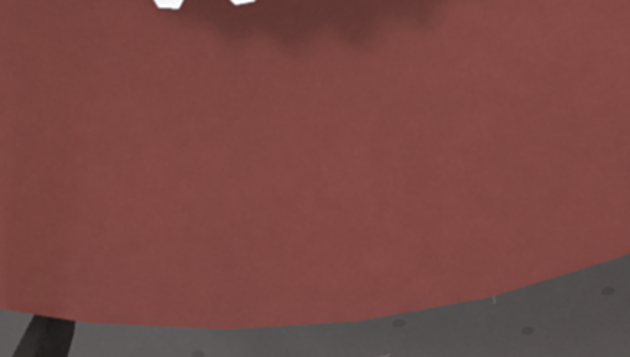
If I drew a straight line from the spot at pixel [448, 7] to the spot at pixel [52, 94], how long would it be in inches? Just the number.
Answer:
2
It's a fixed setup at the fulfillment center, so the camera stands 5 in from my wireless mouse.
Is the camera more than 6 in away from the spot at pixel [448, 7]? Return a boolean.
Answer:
false
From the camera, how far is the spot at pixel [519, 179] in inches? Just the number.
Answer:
5
